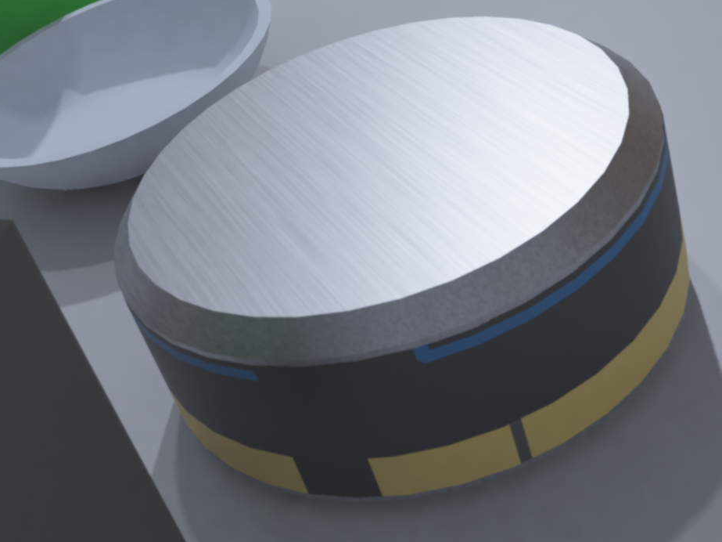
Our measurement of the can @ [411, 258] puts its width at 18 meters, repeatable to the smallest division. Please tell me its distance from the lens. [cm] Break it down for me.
18 meters can't be right, so I'll go by the picture.
Real size ≈ 7.8 cm
Edges: (149, 349), (672, 174)
Apparent size = √((672 - 149)² + (349 - 174)²) = 552 px
Focal length ≈ 1230 px
Distance from the camera = focal length × real size / apparent size = 1230 × 7.8 / 552 = 17.4 cm
